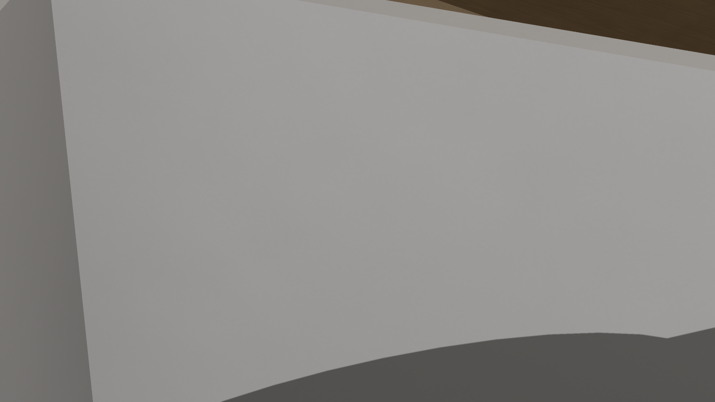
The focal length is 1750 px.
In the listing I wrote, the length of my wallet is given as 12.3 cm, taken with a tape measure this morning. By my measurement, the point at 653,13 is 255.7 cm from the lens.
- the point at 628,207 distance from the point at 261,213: 8.4 cm
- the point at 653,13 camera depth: 255.7 cm
